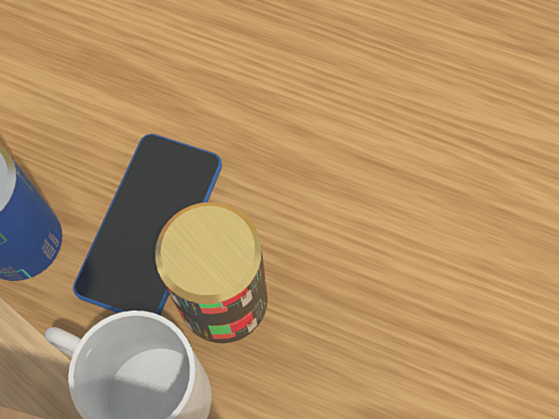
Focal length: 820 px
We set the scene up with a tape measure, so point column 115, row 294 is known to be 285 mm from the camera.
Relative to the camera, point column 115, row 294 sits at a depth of 285 mm.
